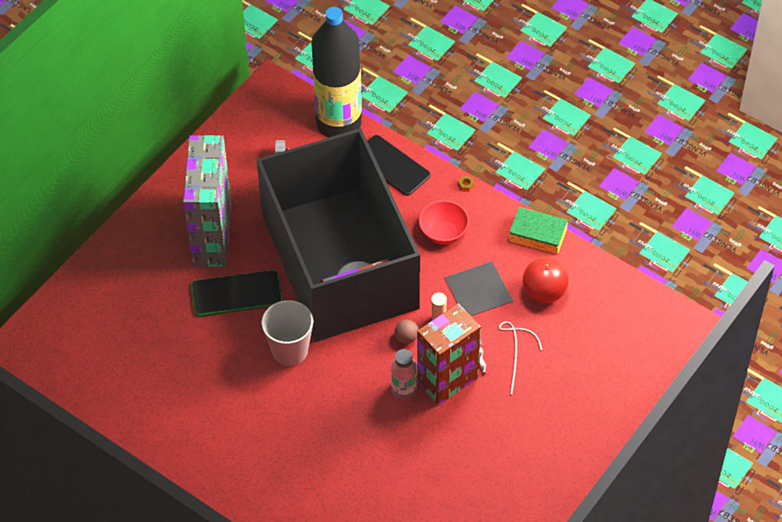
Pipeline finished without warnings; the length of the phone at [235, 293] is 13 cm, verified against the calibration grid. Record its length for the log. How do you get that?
True size = 13.0 cm (from the question)
So the length is 13.0 cm.
